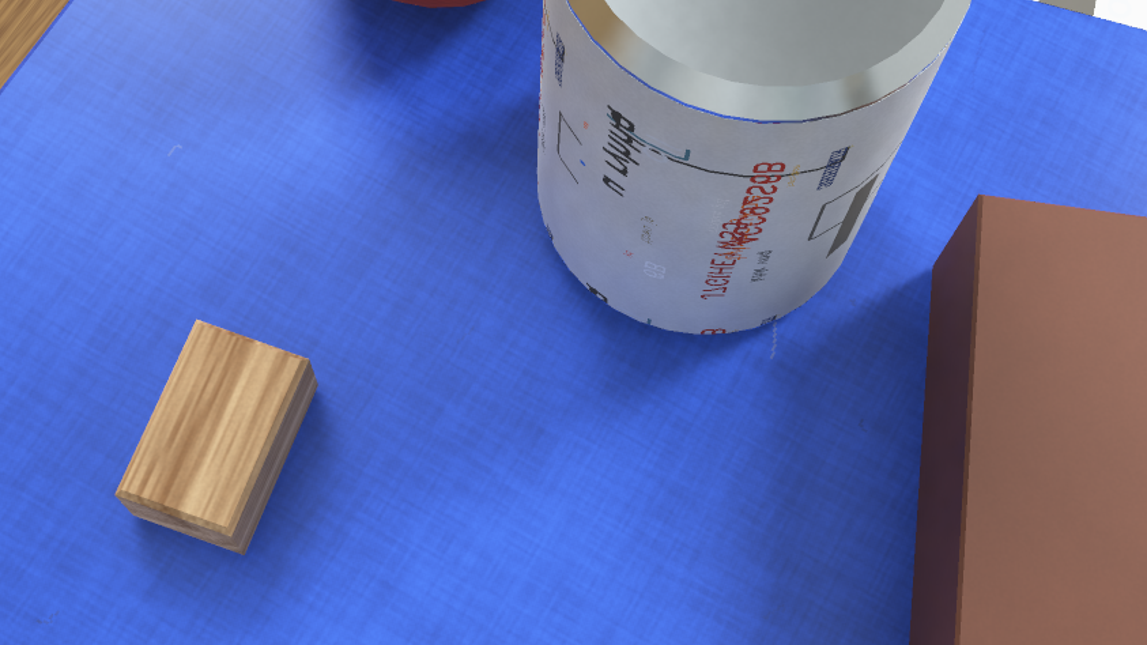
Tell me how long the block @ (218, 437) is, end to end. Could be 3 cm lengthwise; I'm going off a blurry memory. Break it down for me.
Distance from the camera ≈ 33.8 cm
Edge pixels: (177, 529), (258, 342)
Size in pixels = sqrt((258 - 177)^2 + (529 - 342)^2) = 204 px
Focal length ≈ 1660 px
Actual size = distance from the camera * size in pixels / focal length = 33.8 * 204 / 1660 = 4.2 cm
